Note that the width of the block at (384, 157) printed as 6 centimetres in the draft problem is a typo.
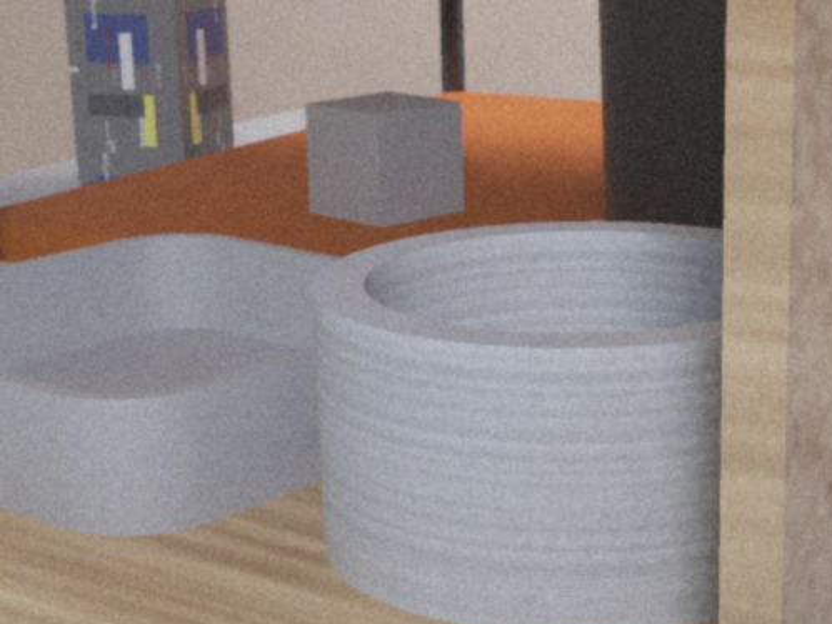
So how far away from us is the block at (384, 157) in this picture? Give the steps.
Real span: about 4.7 cm
Opposite edges: (308, 161), (462, 156)
Apparent span = sqrt((462 - 308)^2 + (161 - 156)^2) = 154 px
Focal length: about 2010 px
Depth = focal length * real span / apparent span = 2010 * 4.7 / 154 = 61.3 cm
